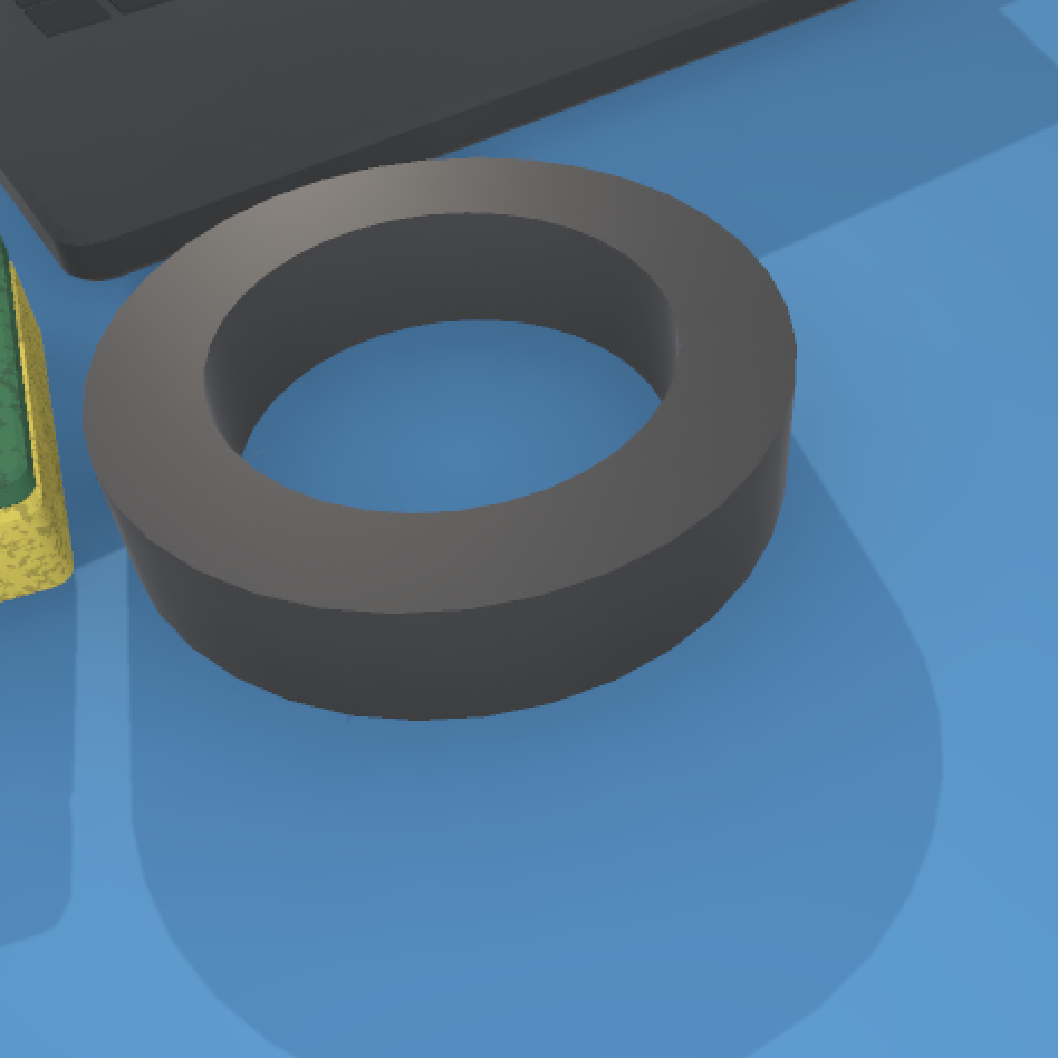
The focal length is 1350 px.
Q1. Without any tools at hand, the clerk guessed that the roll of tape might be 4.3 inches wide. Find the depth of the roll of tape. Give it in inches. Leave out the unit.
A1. 7.2

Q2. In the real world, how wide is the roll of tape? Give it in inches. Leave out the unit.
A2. 4.2

